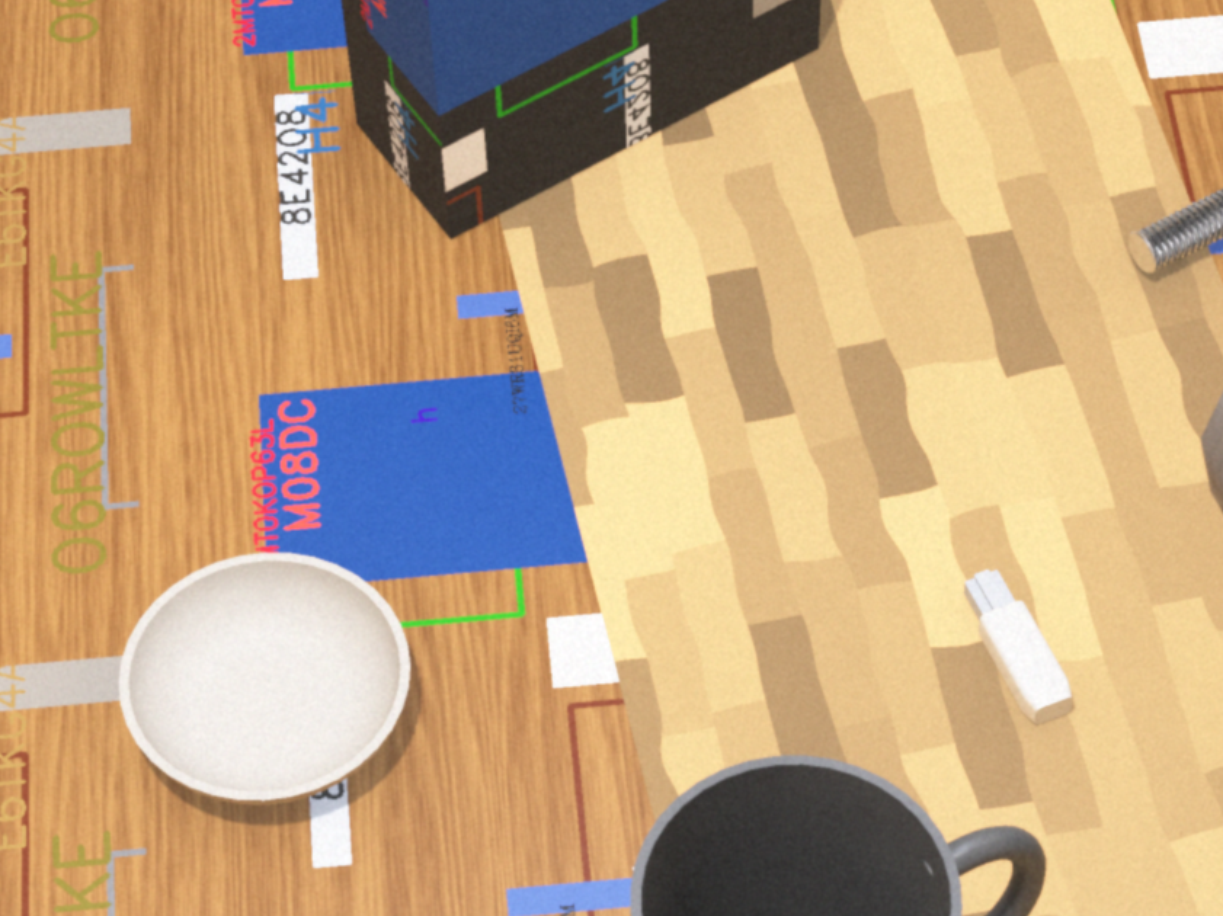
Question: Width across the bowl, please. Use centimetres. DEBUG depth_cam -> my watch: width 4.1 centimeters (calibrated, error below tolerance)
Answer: ~9.1 centimeters

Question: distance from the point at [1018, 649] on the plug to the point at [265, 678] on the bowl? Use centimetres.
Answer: ~24.2 centimeters

